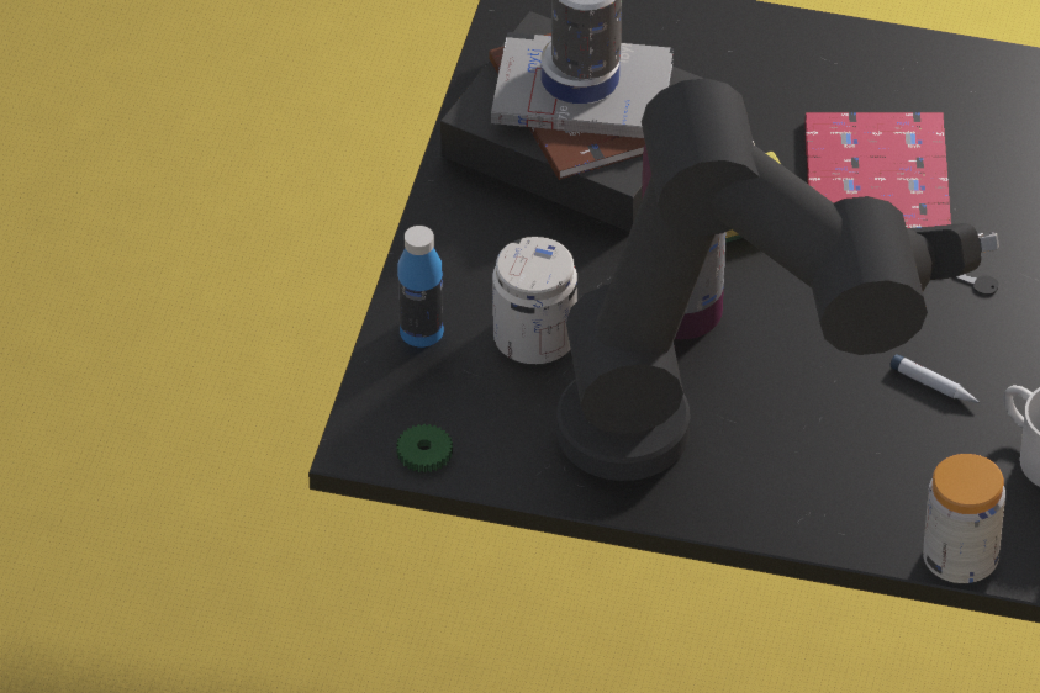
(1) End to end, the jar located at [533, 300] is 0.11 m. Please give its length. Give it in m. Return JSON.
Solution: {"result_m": 0.11}
